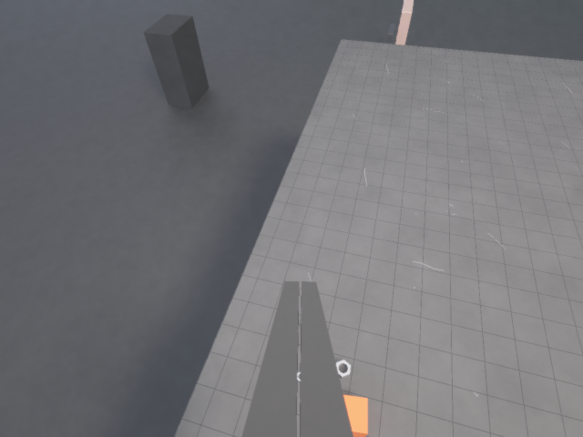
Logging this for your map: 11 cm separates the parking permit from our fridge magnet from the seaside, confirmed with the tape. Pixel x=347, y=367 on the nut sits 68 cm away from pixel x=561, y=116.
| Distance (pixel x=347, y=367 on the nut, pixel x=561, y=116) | 68 cm |
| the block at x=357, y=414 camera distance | 33.4 cm |
